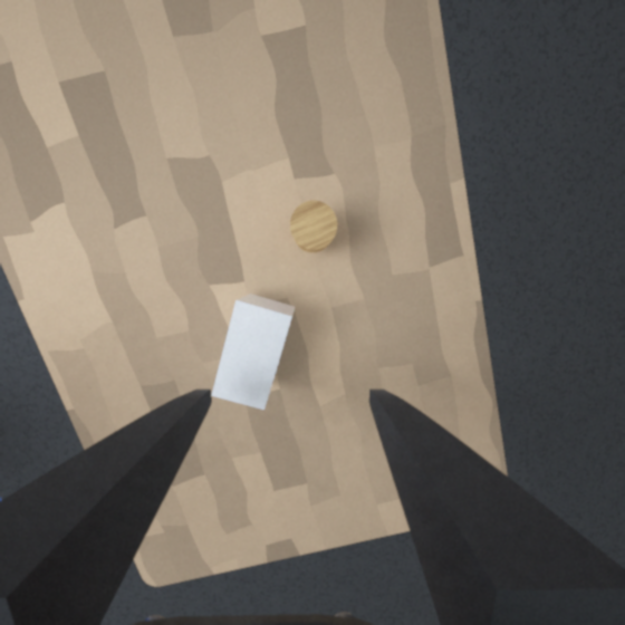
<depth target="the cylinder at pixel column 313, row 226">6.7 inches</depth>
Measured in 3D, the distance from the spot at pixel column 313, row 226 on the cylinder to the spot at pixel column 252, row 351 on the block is 3.6 inches.
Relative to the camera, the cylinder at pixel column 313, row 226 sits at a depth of 6.7 inches.
